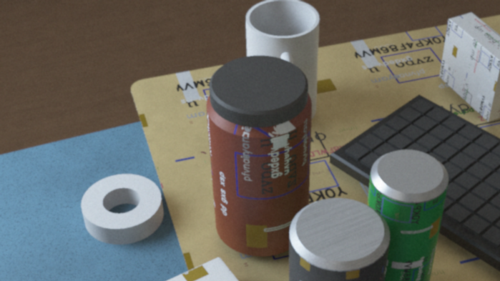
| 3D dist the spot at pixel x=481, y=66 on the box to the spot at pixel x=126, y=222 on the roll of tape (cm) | 36.8 |
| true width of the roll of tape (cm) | 6.5 |
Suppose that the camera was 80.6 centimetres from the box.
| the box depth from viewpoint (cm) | 80.6 |
